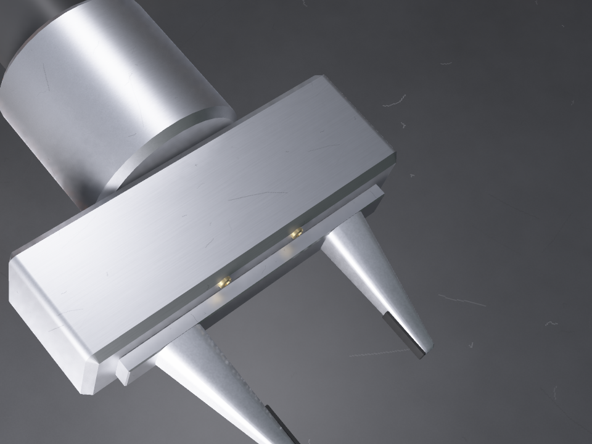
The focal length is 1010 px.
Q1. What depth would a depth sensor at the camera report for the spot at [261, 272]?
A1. 35.8 centimeters

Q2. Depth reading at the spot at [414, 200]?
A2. 65 centimeters

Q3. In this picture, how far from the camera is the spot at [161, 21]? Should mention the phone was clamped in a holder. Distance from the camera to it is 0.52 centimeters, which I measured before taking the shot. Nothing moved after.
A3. 0.52 centimeters can't be right. It looks like about 71.8 centimeters.

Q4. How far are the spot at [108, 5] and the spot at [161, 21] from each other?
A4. 35.8 centimeters

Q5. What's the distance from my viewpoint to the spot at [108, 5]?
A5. 36.7 centimeters

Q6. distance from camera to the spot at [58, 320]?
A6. 32.1 centimeters

